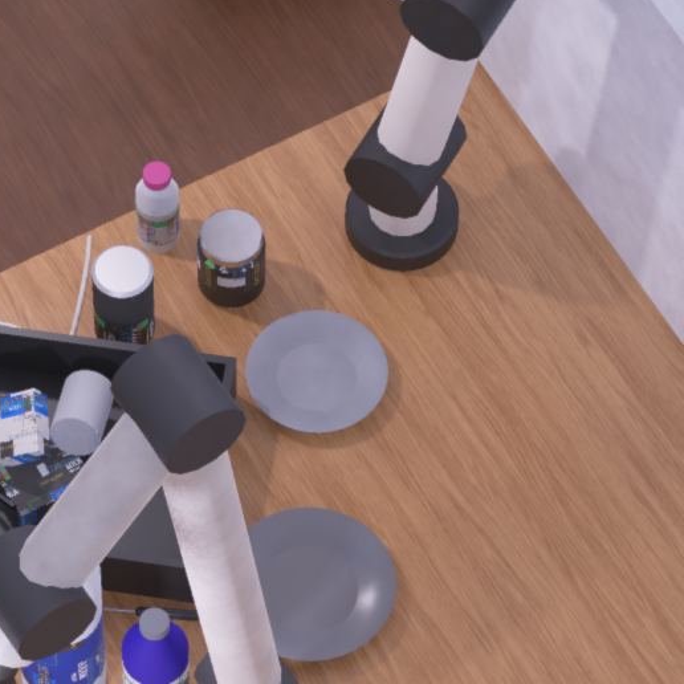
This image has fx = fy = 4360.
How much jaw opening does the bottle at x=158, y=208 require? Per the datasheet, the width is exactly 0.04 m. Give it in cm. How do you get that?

Actual size ≈ 4.0 cm (as stated)
No estimate is needed, so the answer is 4.0 cm.
